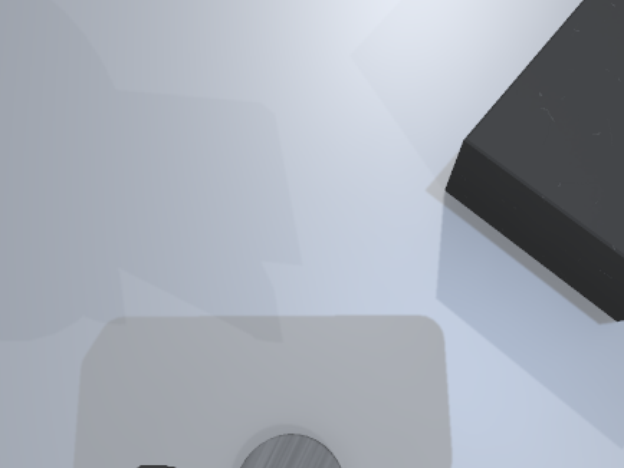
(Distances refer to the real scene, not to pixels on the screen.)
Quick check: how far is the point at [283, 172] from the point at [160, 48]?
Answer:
4.8 centimetres.
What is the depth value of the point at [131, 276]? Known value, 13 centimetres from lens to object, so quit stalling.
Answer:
13 centimetres.
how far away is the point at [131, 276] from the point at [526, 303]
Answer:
8.6 centimetres.
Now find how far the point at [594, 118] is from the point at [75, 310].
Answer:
11.2 centimetres.
